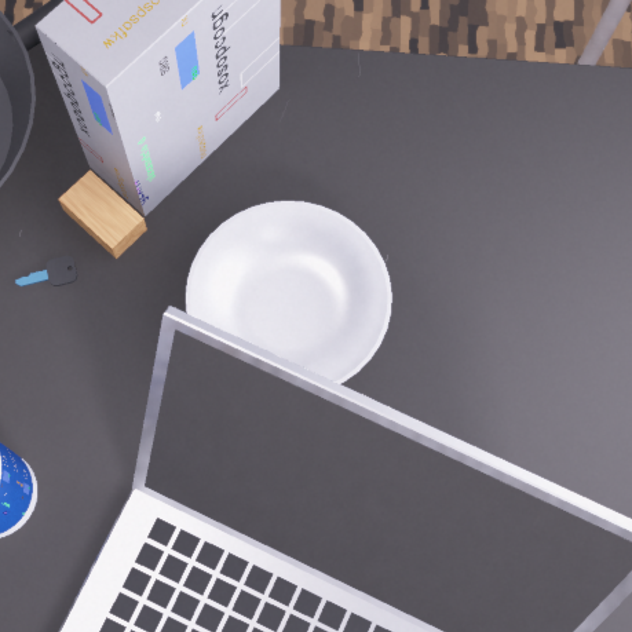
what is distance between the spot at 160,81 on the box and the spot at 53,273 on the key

198 millimetres

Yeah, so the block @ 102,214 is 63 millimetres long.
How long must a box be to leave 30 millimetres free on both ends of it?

123 millimetres

